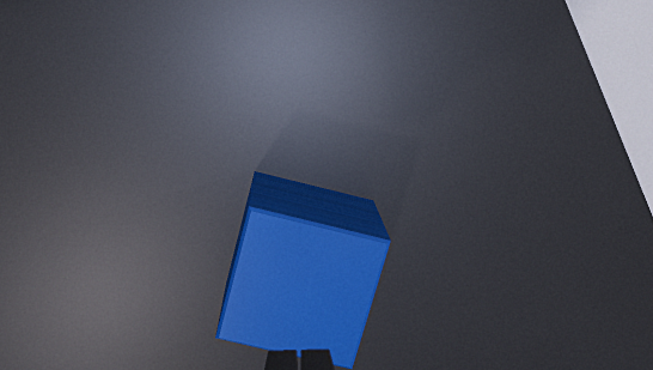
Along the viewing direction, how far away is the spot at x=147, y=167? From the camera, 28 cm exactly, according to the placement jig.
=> 28 cm
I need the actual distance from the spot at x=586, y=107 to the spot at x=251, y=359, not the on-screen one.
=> 17.3 cm
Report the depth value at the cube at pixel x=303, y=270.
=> 24.2 cm
